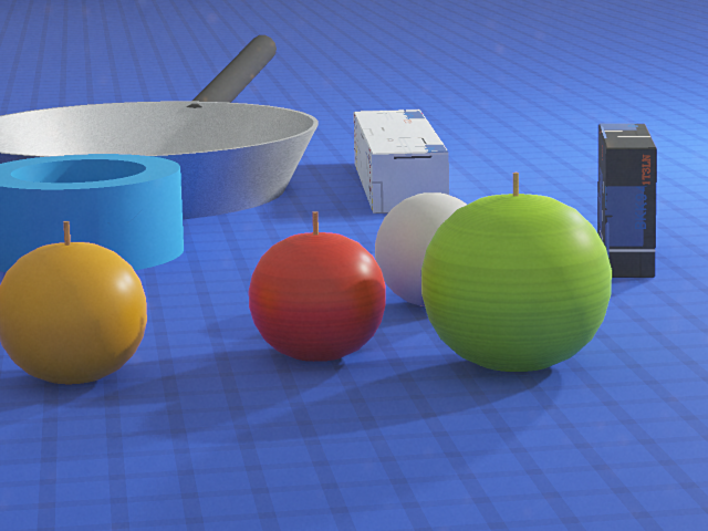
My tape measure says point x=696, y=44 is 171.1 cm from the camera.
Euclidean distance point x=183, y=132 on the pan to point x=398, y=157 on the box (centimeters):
20.1
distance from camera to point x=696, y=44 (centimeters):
171.1
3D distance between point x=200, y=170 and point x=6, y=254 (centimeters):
13.4
